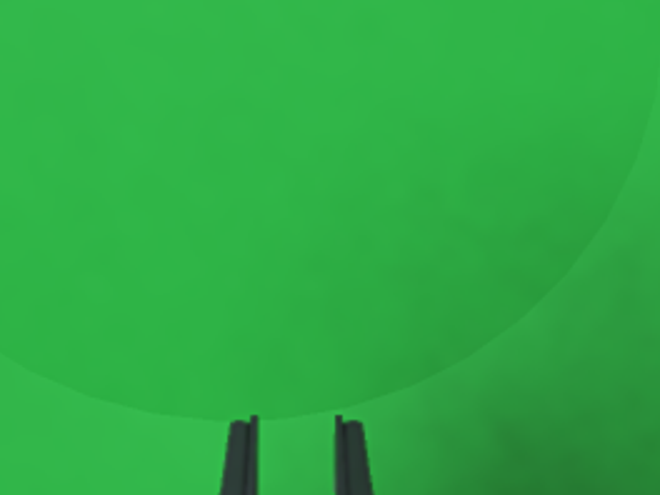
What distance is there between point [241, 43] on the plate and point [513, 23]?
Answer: about 5 cm
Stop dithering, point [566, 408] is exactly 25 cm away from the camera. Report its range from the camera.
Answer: 25 cm
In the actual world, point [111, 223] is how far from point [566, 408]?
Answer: about 10 cm
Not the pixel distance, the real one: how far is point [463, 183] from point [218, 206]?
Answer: about 5 cm
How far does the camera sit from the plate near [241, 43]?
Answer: about 21 cm
